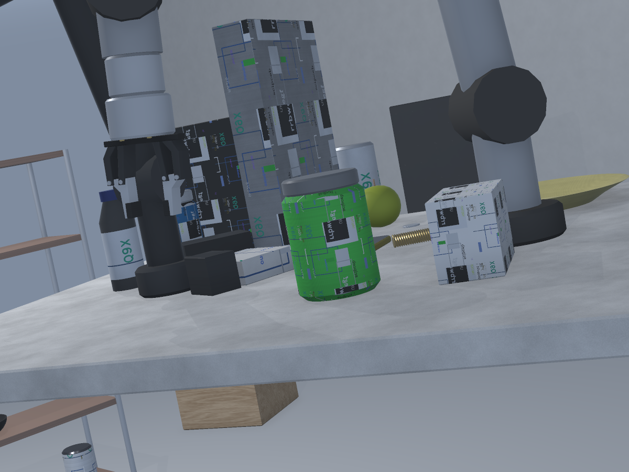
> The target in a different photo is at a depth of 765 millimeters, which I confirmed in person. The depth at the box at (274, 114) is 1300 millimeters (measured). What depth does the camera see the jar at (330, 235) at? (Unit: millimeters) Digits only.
933
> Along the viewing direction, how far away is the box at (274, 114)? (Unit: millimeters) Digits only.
1300
